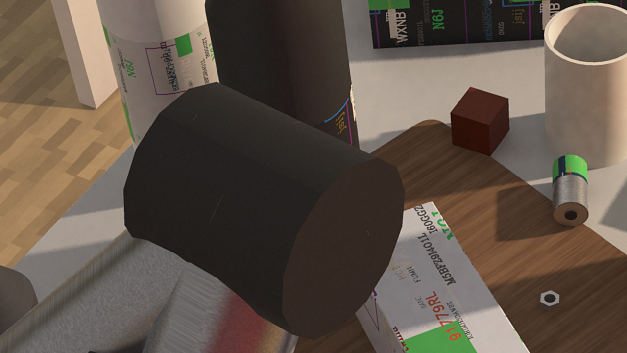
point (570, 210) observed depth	116.2 cm.
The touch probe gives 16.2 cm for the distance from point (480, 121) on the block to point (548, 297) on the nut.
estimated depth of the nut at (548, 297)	112.2 cm.
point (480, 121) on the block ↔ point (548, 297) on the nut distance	16.2 cm.
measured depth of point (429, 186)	121.8 cm.
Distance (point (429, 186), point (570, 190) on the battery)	11.3 cm.
